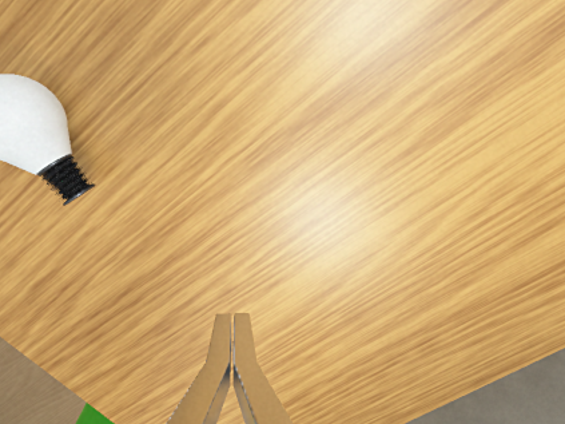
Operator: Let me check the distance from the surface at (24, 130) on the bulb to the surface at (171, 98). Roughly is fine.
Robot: 9 centimeters.
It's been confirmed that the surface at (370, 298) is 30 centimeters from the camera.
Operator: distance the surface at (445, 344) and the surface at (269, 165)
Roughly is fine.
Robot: 24 centimeters.
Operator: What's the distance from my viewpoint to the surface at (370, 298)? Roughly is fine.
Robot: 30 centimeters.
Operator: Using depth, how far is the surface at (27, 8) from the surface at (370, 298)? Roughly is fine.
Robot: 34 centimeters.
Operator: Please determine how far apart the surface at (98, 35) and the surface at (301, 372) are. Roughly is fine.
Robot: 33 centimeters.
